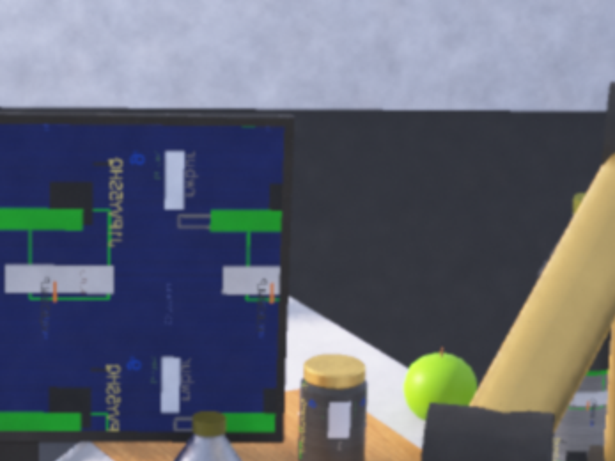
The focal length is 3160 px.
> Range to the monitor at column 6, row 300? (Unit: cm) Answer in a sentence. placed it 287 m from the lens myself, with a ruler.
It looks closer to 287 centimetres, so I'd double-check that 287 m.
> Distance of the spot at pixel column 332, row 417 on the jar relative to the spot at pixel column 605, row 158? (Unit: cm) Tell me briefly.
Just about 64 centimetres.
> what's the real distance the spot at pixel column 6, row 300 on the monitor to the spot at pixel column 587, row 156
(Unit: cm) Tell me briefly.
Roughly 374 centimetres.
